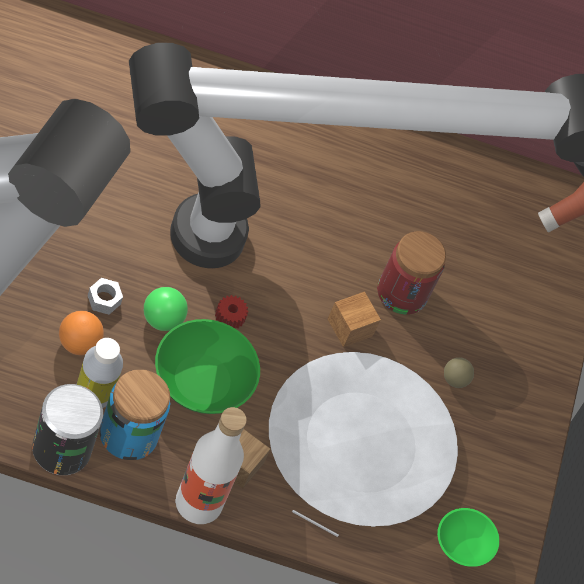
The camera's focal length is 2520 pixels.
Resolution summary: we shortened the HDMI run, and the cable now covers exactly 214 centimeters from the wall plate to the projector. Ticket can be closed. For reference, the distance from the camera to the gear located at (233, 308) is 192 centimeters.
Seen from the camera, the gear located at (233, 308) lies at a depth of 192 centimeters.
